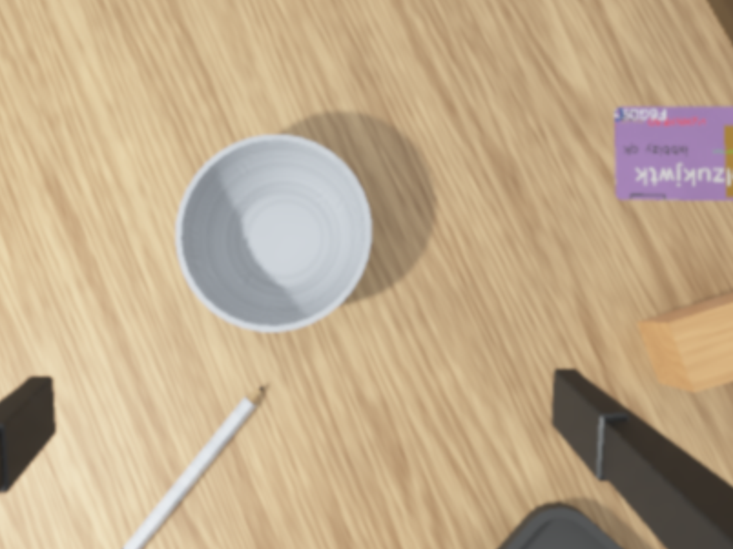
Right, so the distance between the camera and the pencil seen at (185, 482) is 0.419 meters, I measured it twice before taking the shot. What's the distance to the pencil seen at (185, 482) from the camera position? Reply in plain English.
In camera coordinates, the pencil seen at (185, 482) has a depth of 0.419 meters.
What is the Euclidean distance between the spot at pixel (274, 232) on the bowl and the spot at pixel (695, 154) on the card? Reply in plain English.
The straight-line distance between the spot at pixel (274, 232) on the bowl and the spot at pixel (695, 154) on the card is 0.245 meters.
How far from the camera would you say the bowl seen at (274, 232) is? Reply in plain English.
In camera coordinates, the bowl seen at (274, 232) has a depth of 0.428 meters.
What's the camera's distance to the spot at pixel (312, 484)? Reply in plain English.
Seen from the camera, the spot at pixel (312, 484) lies at a depth of 0.422 meters.
